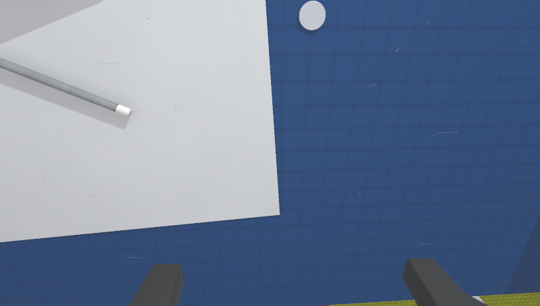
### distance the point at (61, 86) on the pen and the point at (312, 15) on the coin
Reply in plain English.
Straight-line distance, the point at (61, 86) on the pen to the point at (312, 15) on the coin: 8.4 inches.

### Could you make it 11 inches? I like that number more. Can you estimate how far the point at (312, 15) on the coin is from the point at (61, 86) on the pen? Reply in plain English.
A straight line from the point at (61, 86) on the pen to the point at (312, 15) on the coin would be 8.4 inches long.

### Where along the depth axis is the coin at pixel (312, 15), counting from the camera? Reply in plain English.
The distance between the lens and the coin at pixel (312, 15) is 9.7 inches.

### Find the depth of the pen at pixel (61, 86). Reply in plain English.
The z-distance from the camera to the pen at pixel (61, 86) is 9.9 inches.

